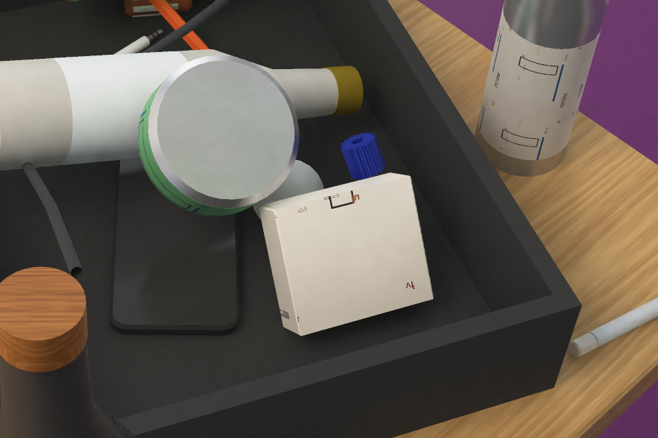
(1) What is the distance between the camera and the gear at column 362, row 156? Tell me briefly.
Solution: Roughly 875 mm from the viewpoint.
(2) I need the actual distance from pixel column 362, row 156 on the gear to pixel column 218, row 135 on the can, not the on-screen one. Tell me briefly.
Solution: approx 88 mm
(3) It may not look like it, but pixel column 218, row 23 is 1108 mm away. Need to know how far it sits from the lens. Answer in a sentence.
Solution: No need to estimate: it's 1108 mm.
